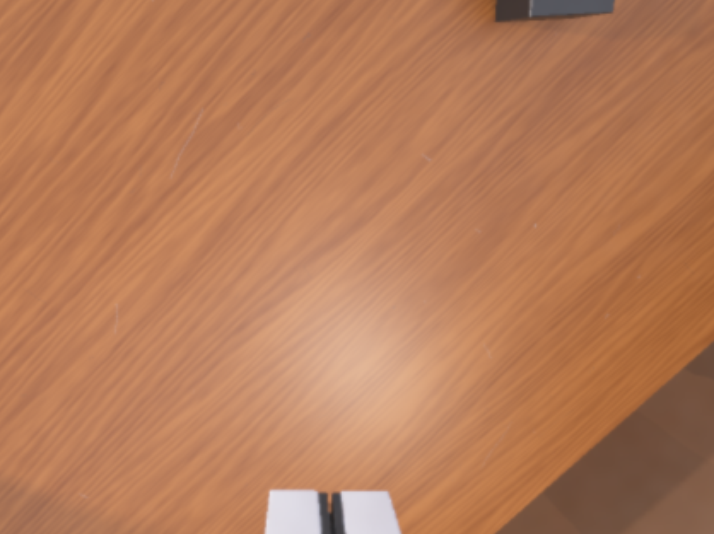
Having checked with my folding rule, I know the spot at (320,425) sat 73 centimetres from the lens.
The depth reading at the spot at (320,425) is 73 centimetres.
